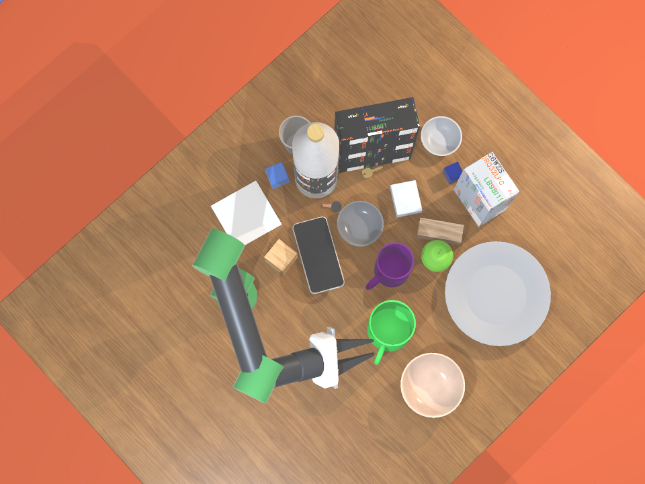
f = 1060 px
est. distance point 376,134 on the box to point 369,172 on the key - 0.22 metres
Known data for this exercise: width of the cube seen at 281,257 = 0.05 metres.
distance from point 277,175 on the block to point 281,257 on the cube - 0.16 metres
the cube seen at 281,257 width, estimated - 0.05 metres
